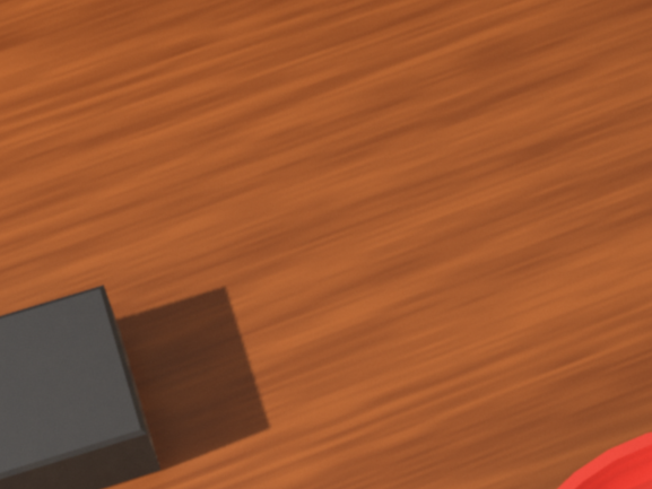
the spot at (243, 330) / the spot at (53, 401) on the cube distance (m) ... 0.07
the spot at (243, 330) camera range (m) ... 0.51
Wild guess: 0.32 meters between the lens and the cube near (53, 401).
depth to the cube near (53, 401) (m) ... 0.46
